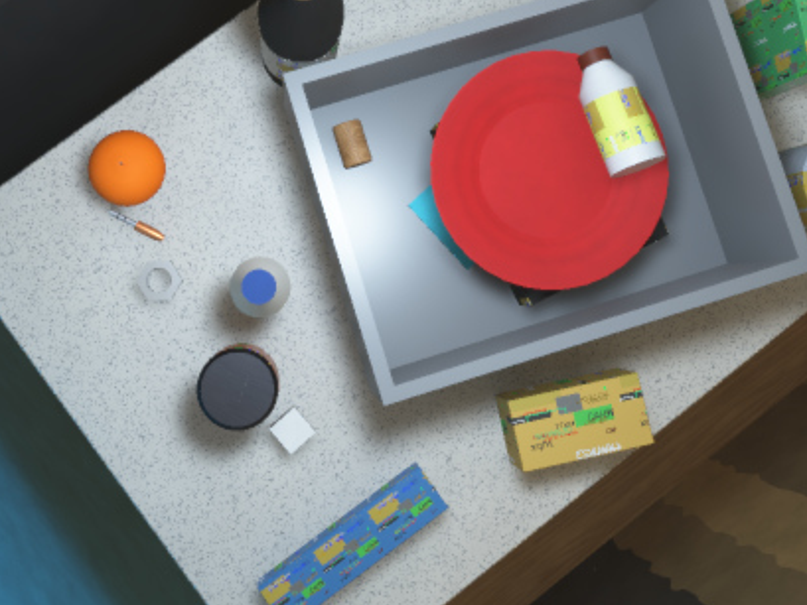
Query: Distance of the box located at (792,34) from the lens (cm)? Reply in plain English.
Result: Roughly 105.8 centimeters.
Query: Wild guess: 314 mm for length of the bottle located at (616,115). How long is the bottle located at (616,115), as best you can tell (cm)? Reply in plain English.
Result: It's about 12 centimeters long.
